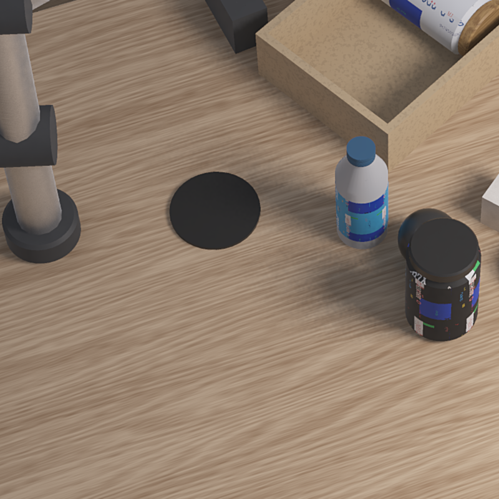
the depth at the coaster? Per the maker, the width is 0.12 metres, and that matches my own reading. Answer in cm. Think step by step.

True span ≈ 12.0 cm (from the question)
Opposite edges: (169, 210), (260, 210)
Span in pixels = 260 − 169 = 91 px
Focal length ≈ 2290 px
Depth = focal length × true span ÷ span in pixels = 2290 × 12.0 ÷ 91 = 302.0 cm
